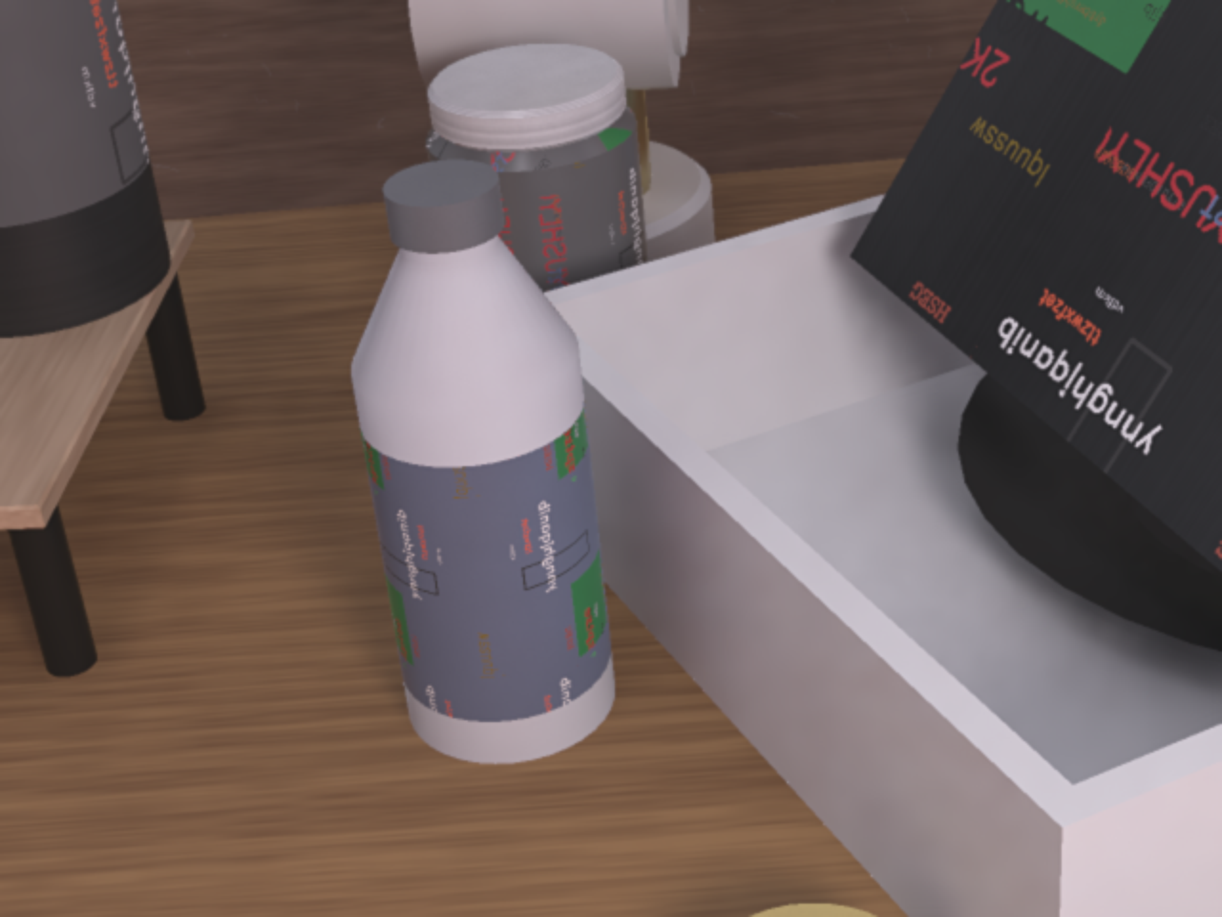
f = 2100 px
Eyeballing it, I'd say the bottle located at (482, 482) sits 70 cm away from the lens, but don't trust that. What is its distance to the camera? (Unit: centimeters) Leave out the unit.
55.2
